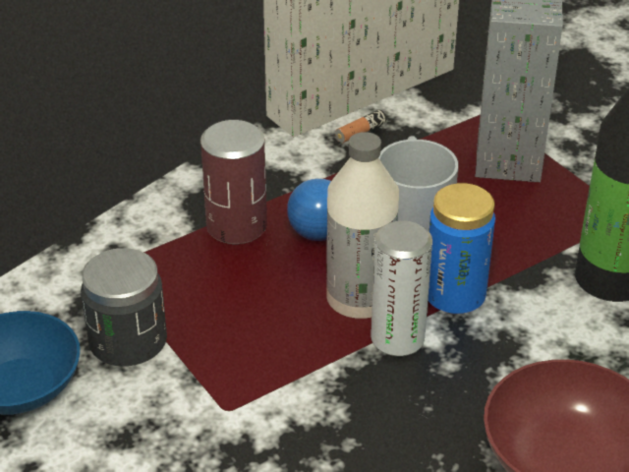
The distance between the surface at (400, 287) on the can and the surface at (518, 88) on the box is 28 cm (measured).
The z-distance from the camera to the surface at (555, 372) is 105.4 cm.
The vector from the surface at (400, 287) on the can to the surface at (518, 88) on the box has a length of 28 cm.
